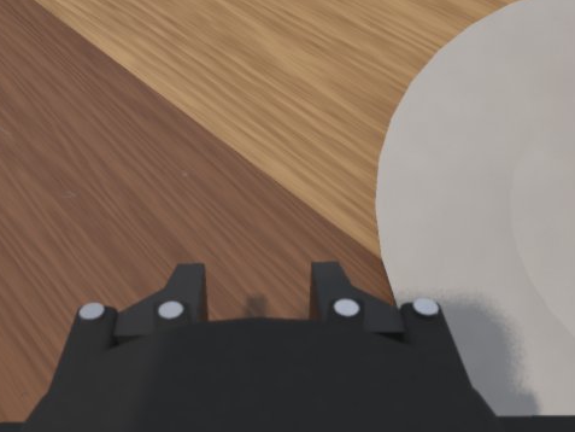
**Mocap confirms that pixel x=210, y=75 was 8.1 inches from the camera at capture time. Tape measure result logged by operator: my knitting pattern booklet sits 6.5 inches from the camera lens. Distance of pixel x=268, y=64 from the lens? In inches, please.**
8.1 inches from the camera.

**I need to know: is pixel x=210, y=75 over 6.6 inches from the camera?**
Yes

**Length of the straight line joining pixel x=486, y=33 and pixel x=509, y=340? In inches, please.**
3.8 inches

